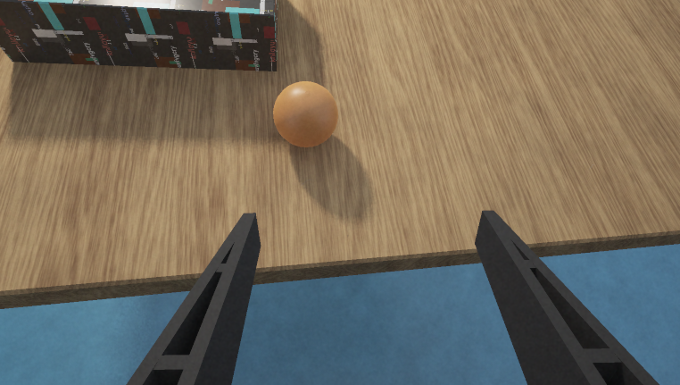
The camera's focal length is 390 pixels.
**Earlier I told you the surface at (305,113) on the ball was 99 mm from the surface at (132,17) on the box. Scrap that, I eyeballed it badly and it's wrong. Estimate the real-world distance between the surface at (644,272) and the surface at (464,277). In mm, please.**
541

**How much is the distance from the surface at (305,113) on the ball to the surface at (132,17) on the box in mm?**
131

